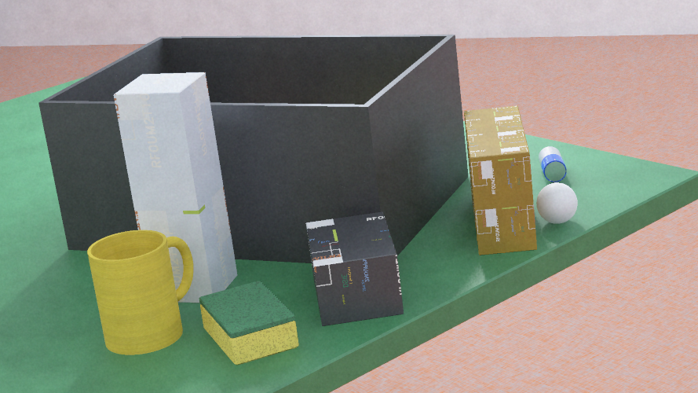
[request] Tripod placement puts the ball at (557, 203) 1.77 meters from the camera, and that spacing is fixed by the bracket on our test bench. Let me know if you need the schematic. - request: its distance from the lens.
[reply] It's 1.77 meters, as stated.
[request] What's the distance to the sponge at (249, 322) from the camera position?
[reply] 1.54 meters from the camera.
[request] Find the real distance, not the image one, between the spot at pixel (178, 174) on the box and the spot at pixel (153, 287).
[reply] Straight line: 0.14 meters.
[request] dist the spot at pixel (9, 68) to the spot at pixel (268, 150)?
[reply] It comes to 4.87 meters.
